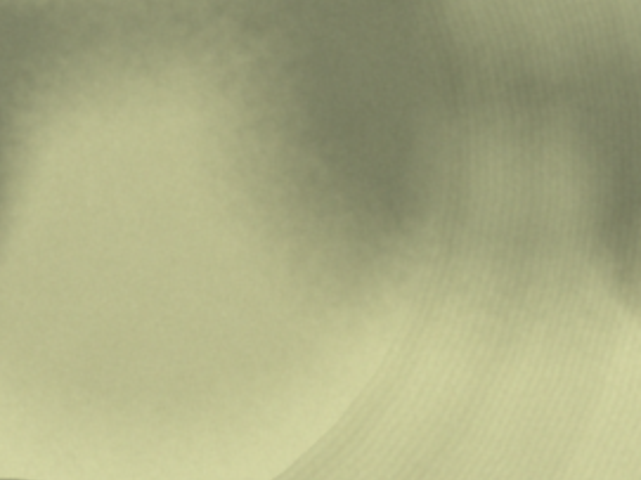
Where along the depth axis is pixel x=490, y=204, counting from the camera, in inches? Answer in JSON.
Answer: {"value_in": 5.1}
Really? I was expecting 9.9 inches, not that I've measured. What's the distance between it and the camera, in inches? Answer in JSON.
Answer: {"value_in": 5.1}
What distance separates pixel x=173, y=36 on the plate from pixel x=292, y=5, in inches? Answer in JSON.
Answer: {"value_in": 0.7}
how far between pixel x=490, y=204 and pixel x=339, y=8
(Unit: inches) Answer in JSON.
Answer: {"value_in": 1.4}
